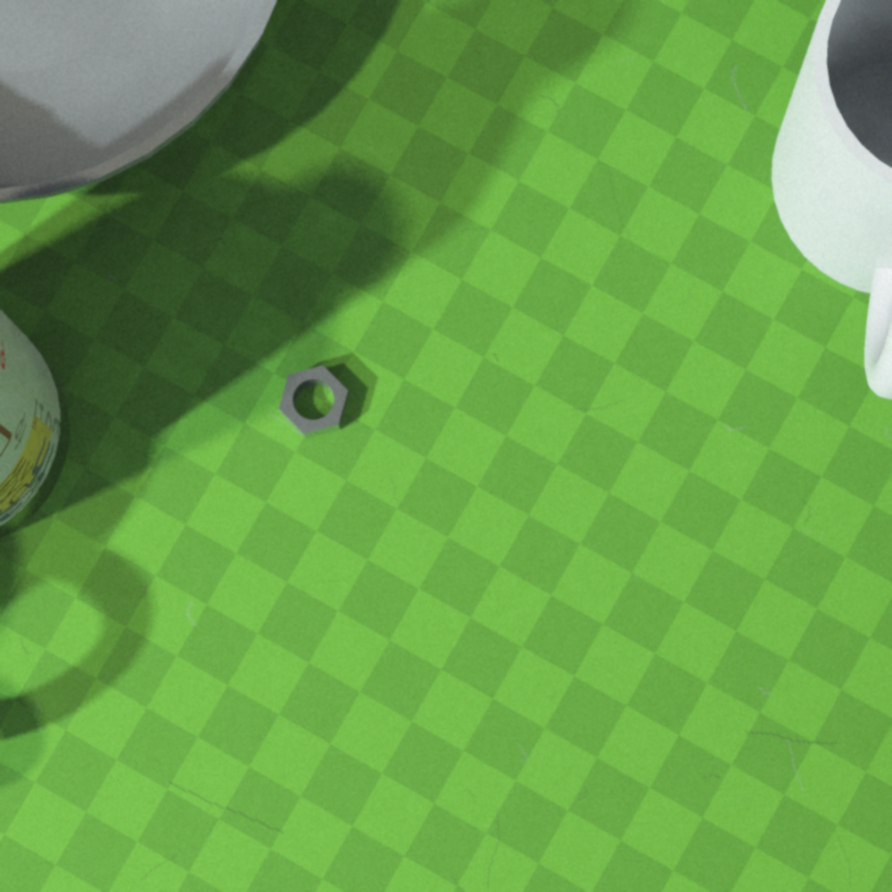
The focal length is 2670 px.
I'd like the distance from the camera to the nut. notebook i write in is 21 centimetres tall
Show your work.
Physical size ≈ 1.9 cm
Endpoints: (288, 375), (340, 427)
Size in the image = √((340 − 288)² + (427 − 375)²) = 74 px
Depth = focal length × physical size ÷ size in the image = 2670 × 1.9 ÷ 74 = 68.6 cm
